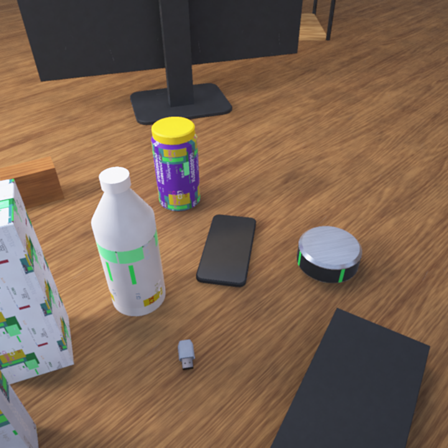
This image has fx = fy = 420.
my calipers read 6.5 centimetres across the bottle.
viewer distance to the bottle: 44.9 centimetres
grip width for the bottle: 6.5 centimetres
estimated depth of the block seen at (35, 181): 67.1 centimetres
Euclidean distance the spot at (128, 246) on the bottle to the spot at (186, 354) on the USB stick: 13.9 centimetres
